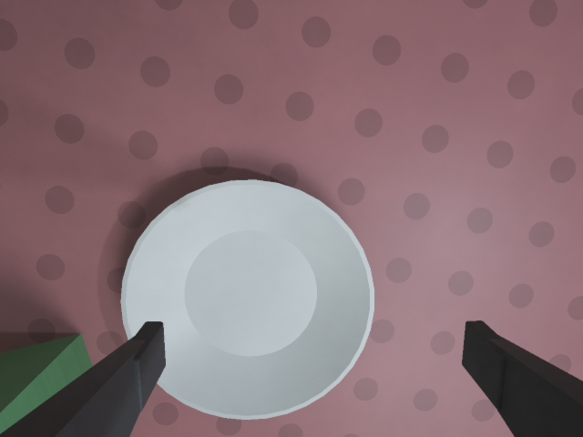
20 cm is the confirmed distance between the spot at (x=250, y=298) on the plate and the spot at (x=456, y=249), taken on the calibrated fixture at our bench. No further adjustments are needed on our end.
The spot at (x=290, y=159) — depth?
36.6 cm

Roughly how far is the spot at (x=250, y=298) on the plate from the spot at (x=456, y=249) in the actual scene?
20 cm

